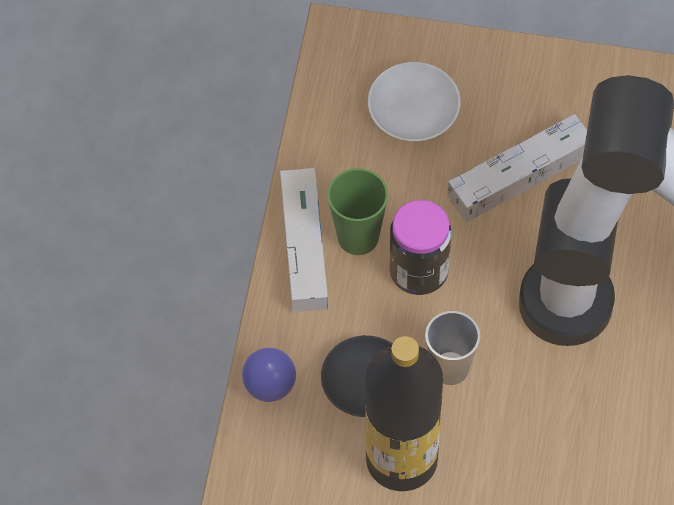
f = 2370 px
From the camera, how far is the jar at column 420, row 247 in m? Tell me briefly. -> 2.89m, roughly.
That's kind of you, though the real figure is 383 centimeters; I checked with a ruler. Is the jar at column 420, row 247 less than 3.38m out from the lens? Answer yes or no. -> no
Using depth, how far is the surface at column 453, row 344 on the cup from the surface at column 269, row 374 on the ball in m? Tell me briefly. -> 0.31m
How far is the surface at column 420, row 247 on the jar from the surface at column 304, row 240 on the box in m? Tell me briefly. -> Straight line: 0.24m.
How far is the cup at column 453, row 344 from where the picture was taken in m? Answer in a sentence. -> The camera is 3.9m from the cup at column 453, row 344.
